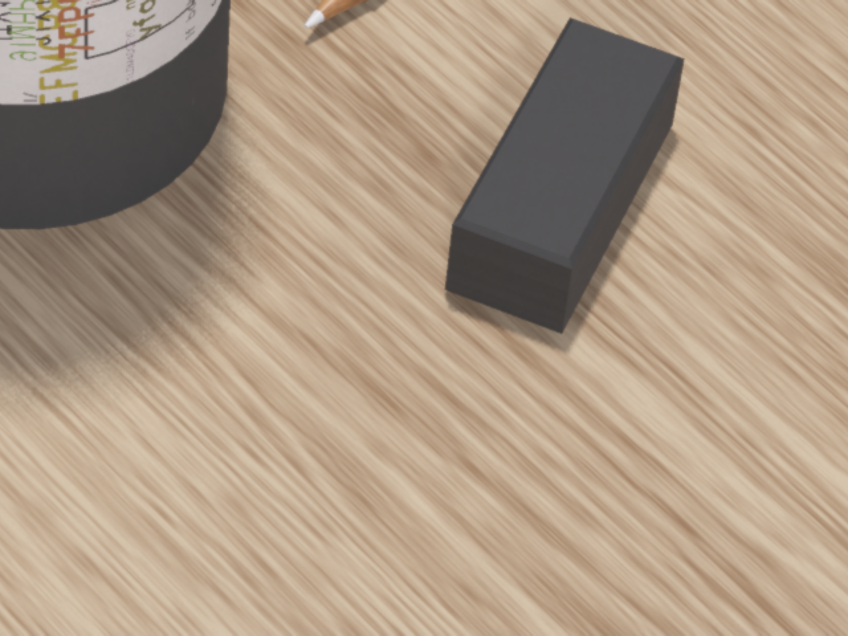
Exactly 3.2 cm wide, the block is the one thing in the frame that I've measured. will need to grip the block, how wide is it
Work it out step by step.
True span = 3.2 cm, as given
No estimate is needed, so the answer is 3.2 cm.
